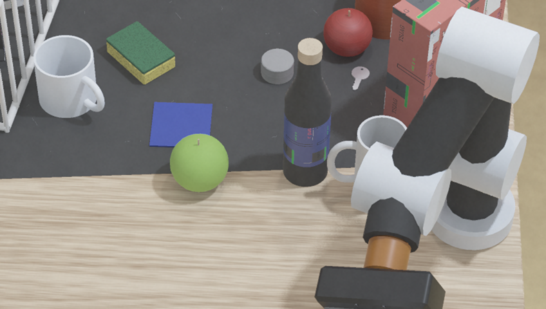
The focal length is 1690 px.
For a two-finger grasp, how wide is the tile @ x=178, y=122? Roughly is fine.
Somewhere near 8 cm.
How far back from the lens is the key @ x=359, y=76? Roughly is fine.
The camera is 236 cm from the key @ x=359, y=76.
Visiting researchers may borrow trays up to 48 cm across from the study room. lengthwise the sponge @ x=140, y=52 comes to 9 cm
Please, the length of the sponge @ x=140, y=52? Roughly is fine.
9 cm end to end.
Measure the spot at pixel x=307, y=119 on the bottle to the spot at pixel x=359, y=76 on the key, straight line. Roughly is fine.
I get 25 cm.
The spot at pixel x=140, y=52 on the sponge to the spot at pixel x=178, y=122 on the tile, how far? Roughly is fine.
Straight line: 12 cm.
